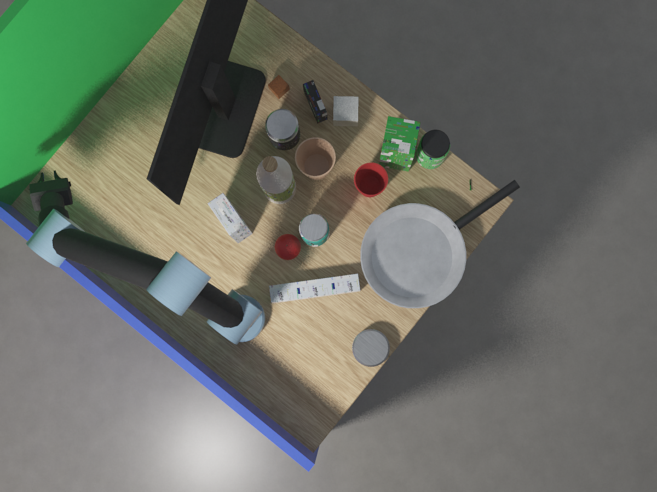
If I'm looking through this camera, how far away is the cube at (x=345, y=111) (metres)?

2.18 m

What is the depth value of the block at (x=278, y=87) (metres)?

2.21 m

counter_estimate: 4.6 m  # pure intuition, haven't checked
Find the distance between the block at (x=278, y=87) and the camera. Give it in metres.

2.21 m

